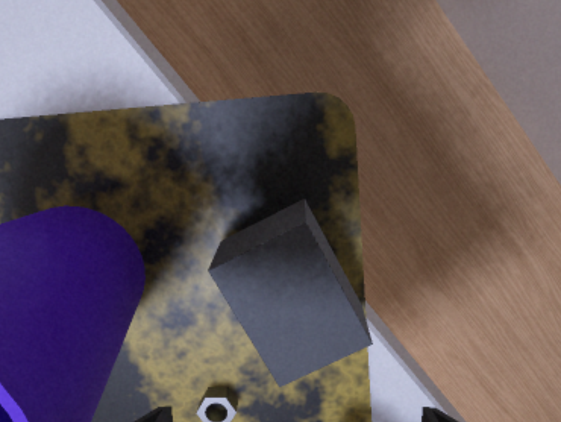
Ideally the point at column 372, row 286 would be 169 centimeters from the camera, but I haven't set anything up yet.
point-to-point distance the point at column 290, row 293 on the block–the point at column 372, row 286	75 centimeters
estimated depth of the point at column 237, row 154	21 centimeters
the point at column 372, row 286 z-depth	91 centimeters
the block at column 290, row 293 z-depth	19 centimeters
